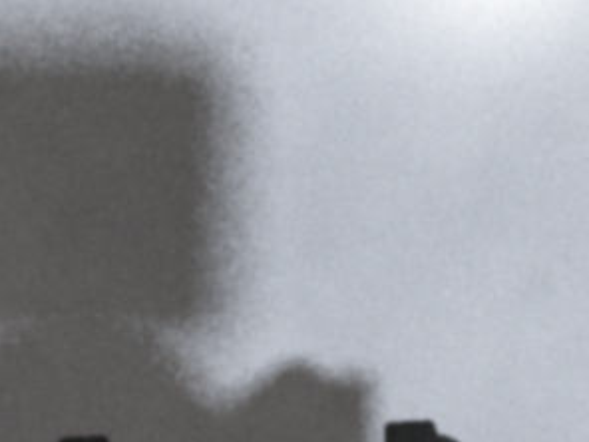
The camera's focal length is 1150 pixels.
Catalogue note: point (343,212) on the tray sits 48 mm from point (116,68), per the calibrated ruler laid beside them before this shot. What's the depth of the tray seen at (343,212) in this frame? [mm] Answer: Depth: 210 mm.
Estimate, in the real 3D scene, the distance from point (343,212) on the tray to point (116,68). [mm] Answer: 48 mm
